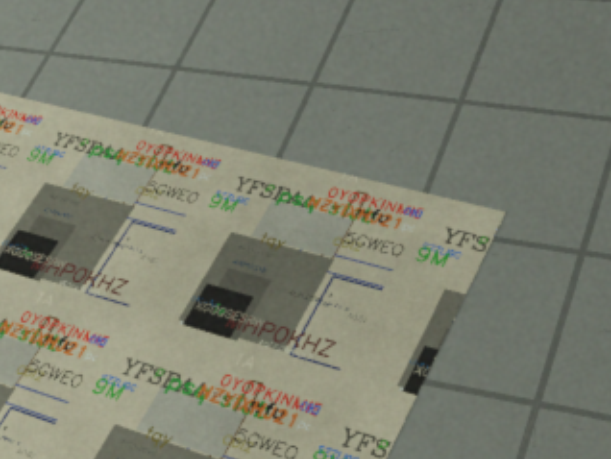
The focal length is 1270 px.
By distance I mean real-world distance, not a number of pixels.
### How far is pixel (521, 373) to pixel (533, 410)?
I get 1.3 centimetres.

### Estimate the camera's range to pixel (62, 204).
I'd estimate 45.3 centimetres.

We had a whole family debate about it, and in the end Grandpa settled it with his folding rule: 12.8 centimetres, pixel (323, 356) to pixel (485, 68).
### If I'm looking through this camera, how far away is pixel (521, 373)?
The camera is 37.1 centimetres from pixel (521, 373).

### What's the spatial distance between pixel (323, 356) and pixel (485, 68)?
Based on your figure, 12.8 centimetres.

